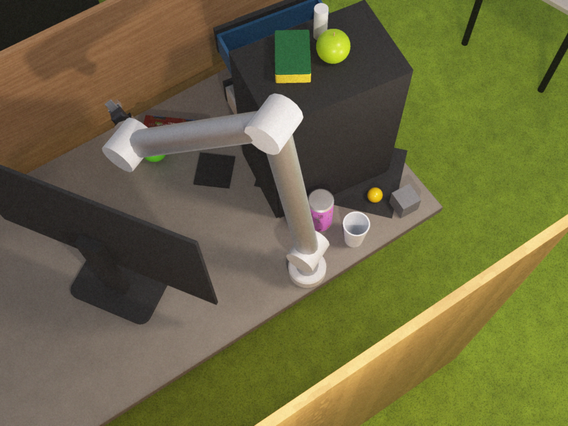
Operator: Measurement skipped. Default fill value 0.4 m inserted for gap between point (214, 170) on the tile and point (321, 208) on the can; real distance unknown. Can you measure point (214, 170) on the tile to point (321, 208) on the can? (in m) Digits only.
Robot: 0.35
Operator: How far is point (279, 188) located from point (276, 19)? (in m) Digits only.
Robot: 0.58
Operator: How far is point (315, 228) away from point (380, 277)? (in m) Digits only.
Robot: 0.81
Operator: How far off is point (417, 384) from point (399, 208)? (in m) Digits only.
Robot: 0.79
